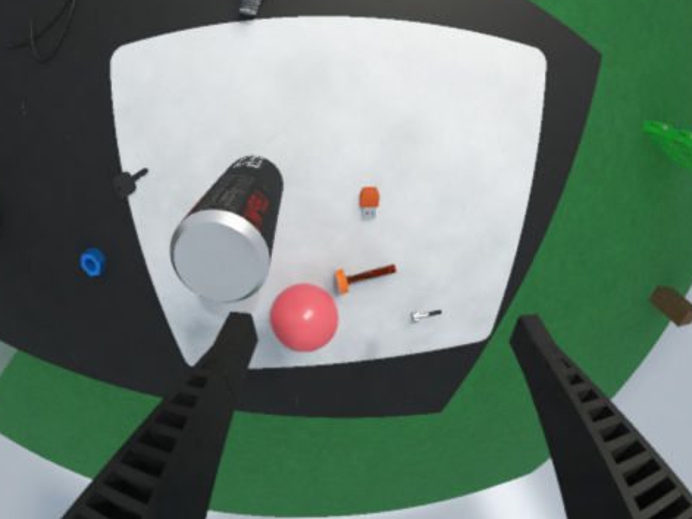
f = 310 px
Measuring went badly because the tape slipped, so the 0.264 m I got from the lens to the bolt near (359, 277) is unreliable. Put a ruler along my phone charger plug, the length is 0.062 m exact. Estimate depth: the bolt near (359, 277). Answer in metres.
0.302 m
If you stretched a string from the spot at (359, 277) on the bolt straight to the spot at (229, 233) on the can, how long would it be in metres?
0.181 m
